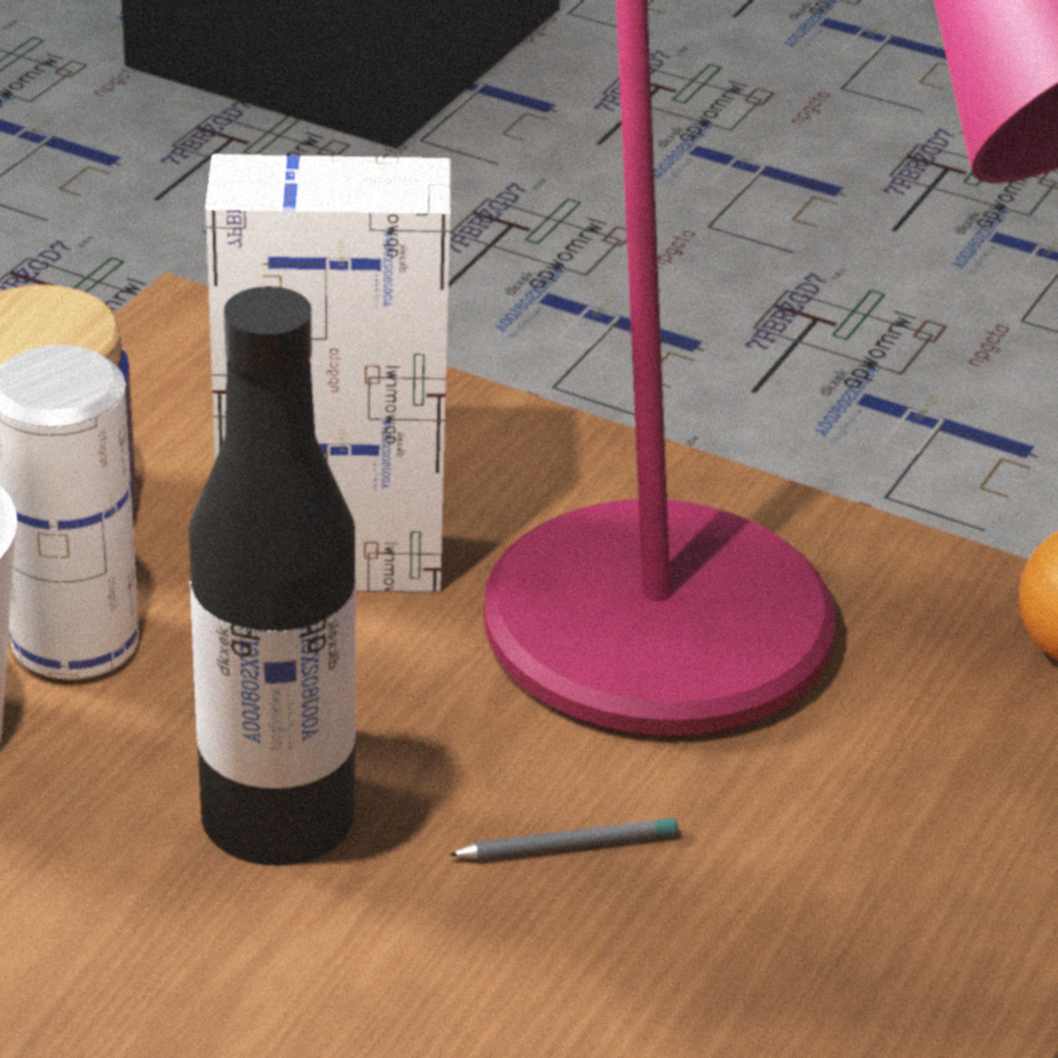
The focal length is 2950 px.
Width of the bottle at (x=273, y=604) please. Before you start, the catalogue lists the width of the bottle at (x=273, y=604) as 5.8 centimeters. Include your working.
True size ≈ 5.8 cm (from the question)
There's nothing to calculate: the width is 5.8 cm.
